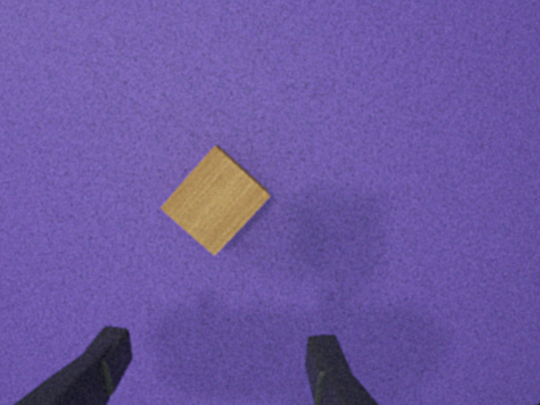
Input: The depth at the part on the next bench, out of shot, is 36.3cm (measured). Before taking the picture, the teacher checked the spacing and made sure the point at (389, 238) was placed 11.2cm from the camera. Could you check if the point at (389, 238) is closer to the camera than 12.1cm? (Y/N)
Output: Y
